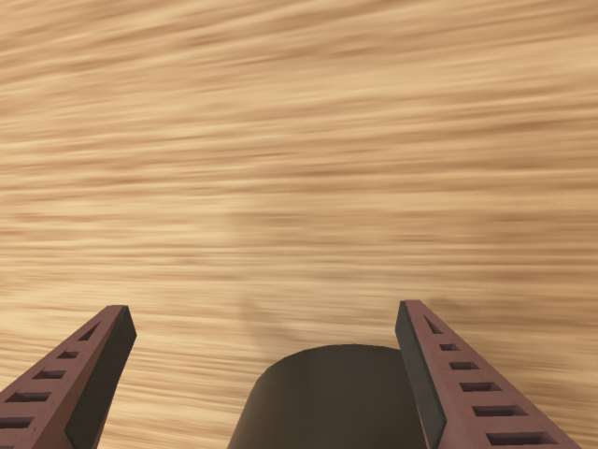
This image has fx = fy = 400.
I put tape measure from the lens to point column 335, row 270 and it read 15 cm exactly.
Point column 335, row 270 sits 15 cm from the camera.
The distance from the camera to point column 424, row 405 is 9.9 cm.
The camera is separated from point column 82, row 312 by 20.3 cm.
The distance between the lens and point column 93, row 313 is 20.1 cm.
